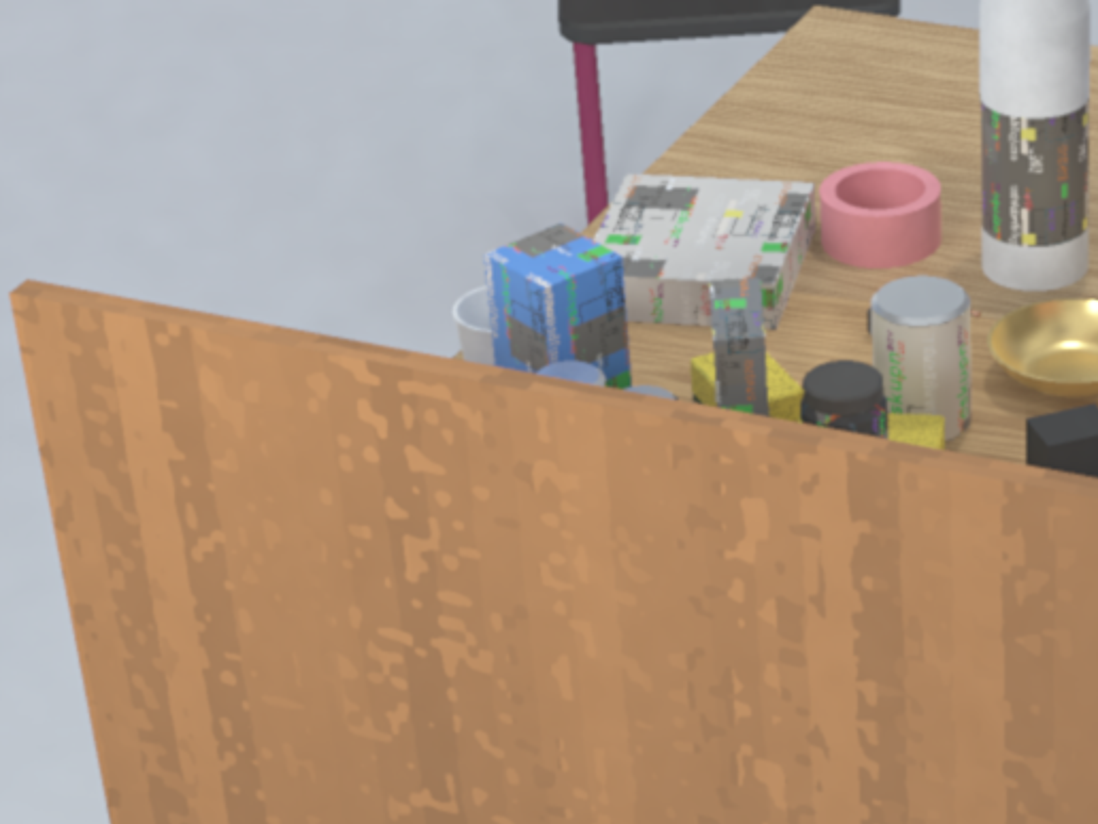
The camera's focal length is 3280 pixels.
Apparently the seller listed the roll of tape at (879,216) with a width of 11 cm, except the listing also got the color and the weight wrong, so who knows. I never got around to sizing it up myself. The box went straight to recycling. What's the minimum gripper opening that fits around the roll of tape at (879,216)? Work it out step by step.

Distance from the camera ≈ 271.7 cm
Edge pixels: (822, 217), (939, 212)
Size in pixels = √((939 − 822)² + (217 − 212)²) = 117 px
True size = distance from the camera × size in pixels / focal length = 271.7 × 117 / 3280 = 9.7 cm
